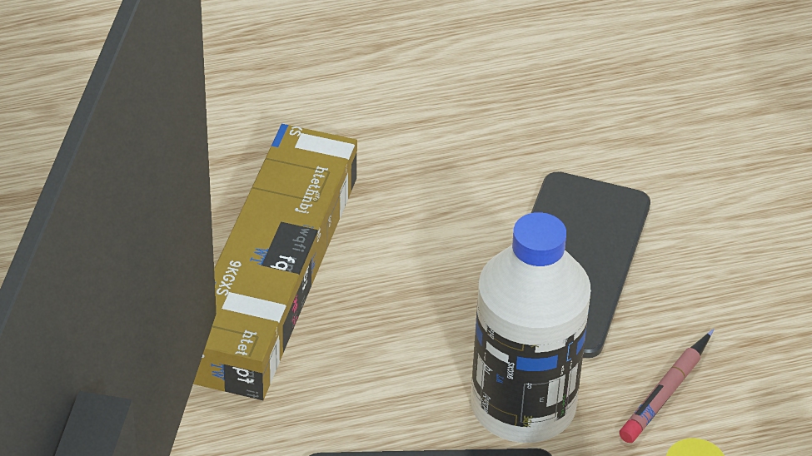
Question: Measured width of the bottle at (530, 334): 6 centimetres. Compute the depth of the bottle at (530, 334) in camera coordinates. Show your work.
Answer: Actual span = 6.0 cm (as stated)
Edge pixels: (475, 322), (585, 332)
Span in the image = √((585 − 475)² + (332 − 322)²) = 110 px
Focal length ≈ 2290 px
Distance from the camera = focal length × actual span / span in the image = 2290 × 6.0 / 110 = 124.9 cm
